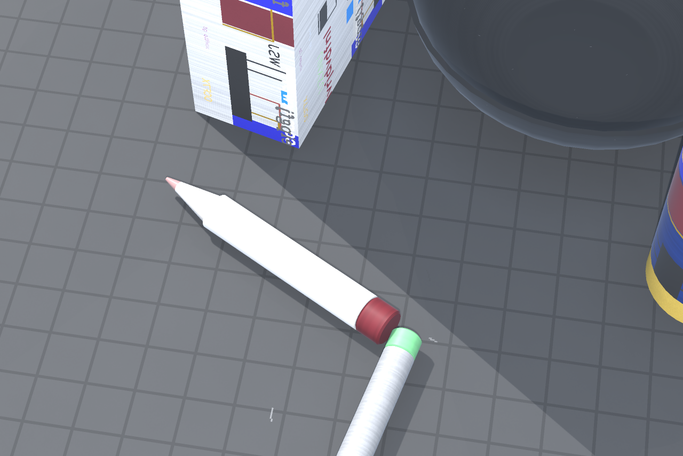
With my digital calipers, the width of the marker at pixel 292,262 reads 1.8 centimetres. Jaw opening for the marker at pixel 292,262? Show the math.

Physical size ≈ 1.8 cm (from the question)
No estimate is needed, so the answer is 1.8 cm.
